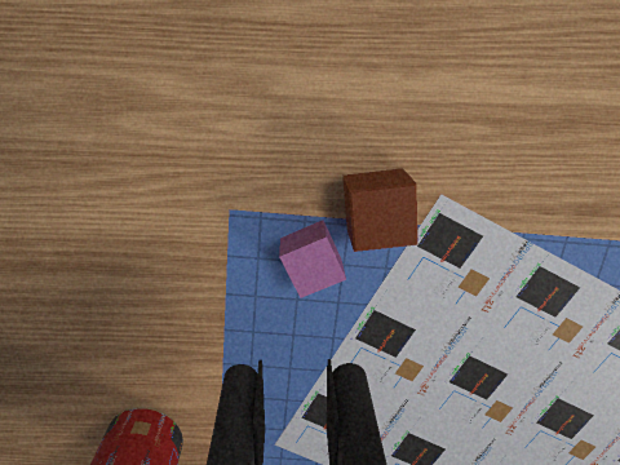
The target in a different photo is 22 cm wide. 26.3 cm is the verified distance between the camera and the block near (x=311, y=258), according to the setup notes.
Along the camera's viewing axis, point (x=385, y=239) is 25.4 cm out.
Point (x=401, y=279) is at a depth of 30 cm.
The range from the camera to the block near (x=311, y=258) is 26.3 cm.
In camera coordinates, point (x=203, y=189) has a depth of 27.6 cm.
